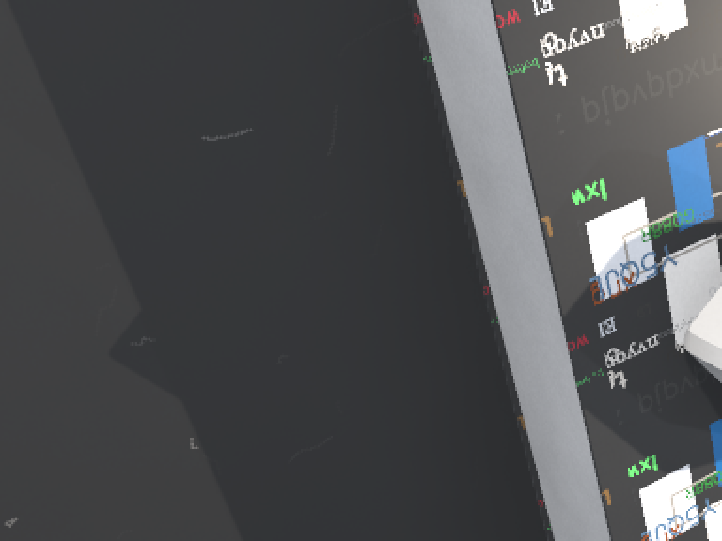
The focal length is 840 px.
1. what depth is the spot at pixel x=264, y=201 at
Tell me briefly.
6.4 inches, roughly.
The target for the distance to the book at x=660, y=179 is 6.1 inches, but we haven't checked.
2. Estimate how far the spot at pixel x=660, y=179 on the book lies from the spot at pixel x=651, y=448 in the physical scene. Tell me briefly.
It's about 2.2 inches.
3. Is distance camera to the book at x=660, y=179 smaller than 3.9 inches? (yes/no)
no
